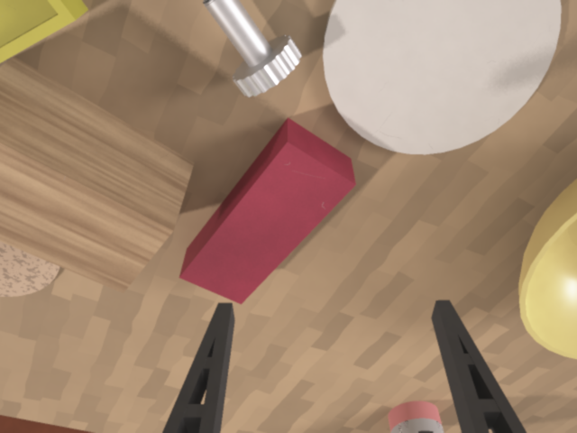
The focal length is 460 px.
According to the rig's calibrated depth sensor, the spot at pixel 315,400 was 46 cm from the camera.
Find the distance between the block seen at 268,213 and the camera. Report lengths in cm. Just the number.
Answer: 27.4
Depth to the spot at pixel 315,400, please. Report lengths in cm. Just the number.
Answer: 46
